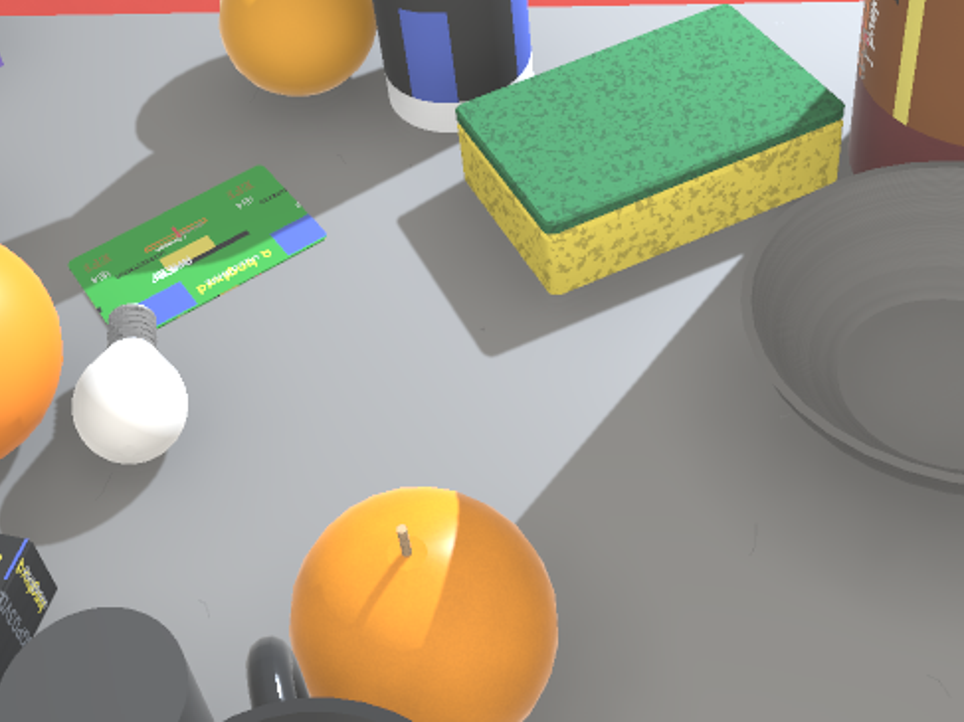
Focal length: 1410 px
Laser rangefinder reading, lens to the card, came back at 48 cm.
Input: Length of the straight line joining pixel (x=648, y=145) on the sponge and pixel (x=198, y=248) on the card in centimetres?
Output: 15.3 cm
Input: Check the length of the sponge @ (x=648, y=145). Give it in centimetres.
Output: 10.8 cm
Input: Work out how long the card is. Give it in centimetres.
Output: 7.7 cm
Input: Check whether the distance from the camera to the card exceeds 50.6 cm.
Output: no
